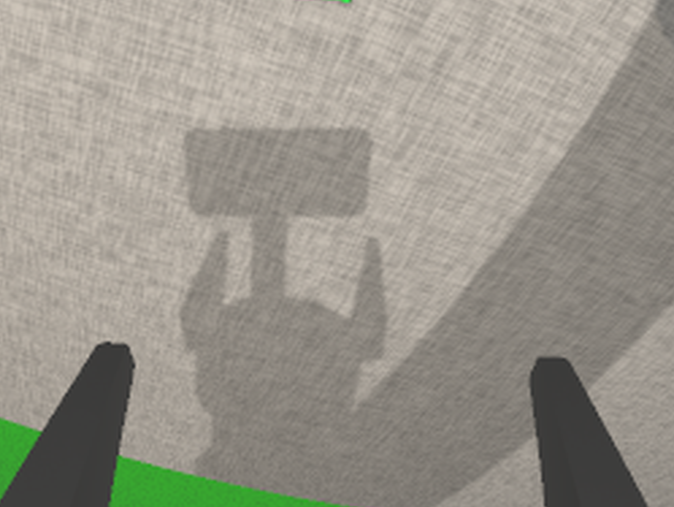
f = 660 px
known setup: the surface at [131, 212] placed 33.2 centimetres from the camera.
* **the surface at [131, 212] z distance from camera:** 33.2 centimetres.
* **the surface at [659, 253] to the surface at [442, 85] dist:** 17.4 centimetres.
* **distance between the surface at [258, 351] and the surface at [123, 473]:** 207.4 centimetres.
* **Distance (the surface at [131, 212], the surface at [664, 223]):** 28.9 centimetres.
